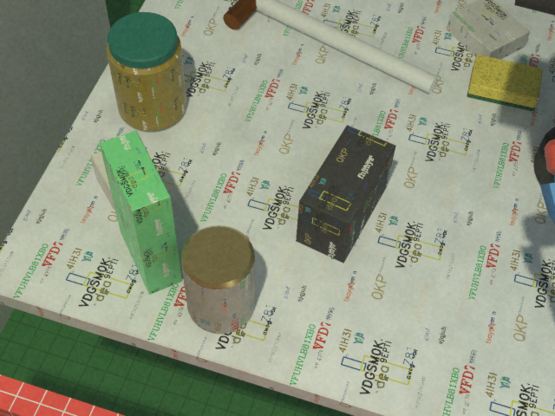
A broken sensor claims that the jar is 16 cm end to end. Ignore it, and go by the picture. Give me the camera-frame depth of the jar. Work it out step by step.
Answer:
Actual size ≈ 14.6 cm
Opposite edges: (140, 12), (151, 130)
Size in the image = √((151 - 140)² + (130 - 12)²) = 119 px
Focal length ≈ 860 px
Distance from the camera = focal length × actual size / size in the image = 860 × 14.6 / 119 = 105.5 cm
